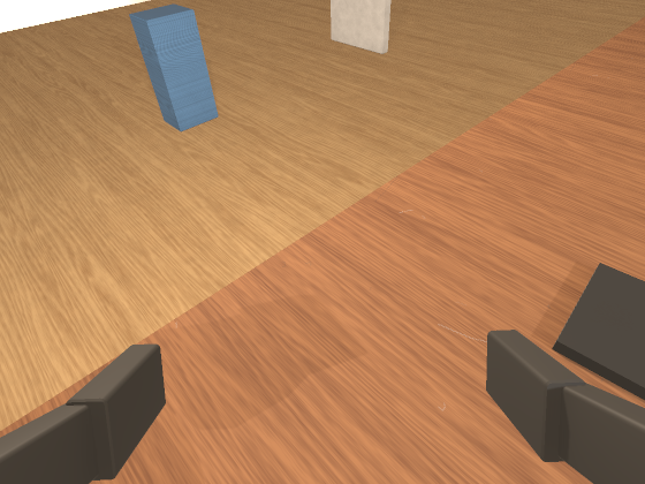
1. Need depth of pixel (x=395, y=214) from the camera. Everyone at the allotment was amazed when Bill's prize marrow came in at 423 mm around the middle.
268 mm
